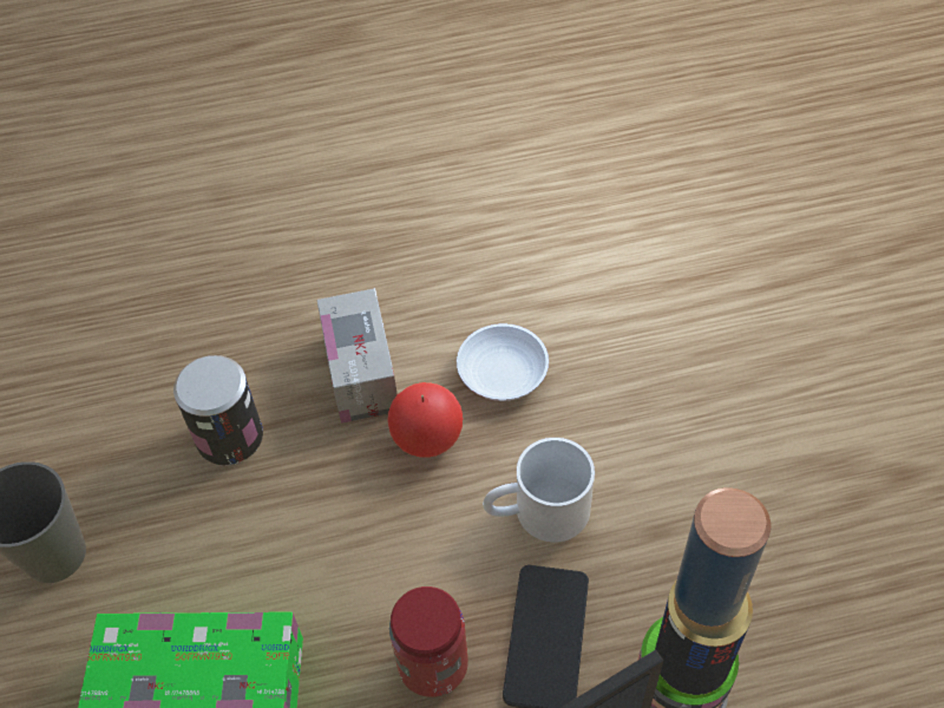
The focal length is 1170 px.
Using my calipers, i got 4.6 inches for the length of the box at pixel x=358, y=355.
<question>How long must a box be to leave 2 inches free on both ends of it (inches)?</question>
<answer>8.6 inches</answer>
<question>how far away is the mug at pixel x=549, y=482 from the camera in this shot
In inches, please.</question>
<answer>about 40.9 inches</answer>
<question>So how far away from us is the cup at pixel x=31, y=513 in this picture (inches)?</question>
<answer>about 39.5 inches</answer>
